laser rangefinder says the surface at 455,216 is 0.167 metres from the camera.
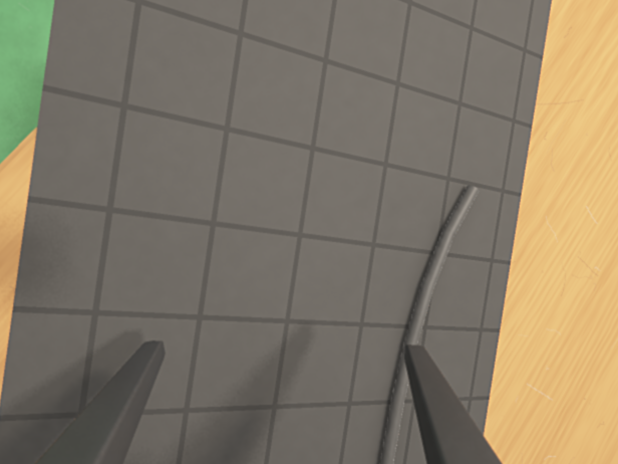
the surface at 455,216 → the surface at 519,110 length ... 0.056 metres.
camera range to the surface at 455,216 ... 0.167 metres.
